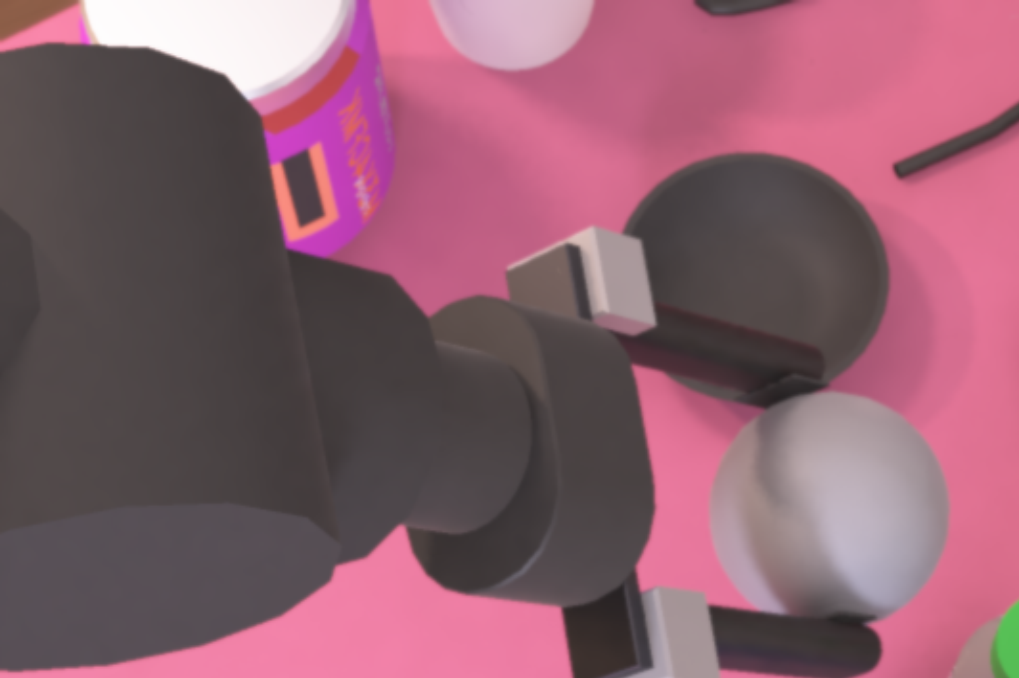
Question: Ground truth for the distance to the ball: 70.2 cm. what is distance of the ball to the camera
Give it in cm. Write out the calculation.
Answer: Distance ~ 70.2 cm (given)
No estimate is needed, so the answer is 70.2 cm.
